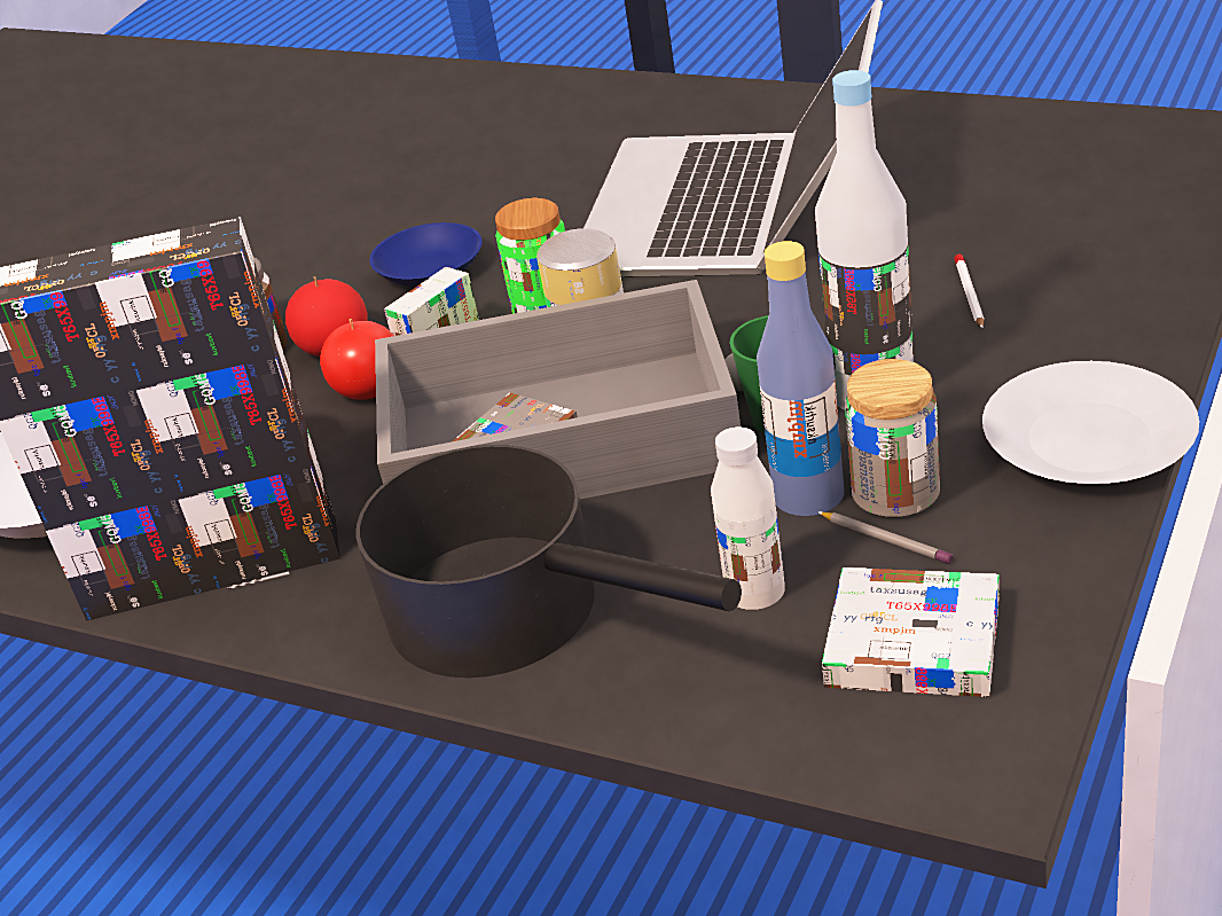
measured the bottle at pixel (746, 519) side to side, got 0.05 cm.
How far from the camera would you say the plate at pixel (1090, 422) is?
1.42 m

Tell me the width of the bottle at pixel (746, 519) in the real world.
I think there's been a mix-up: it looks like 0.05 m, not 0.05 cm.

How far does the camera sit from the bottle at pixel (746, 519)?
1.22 m

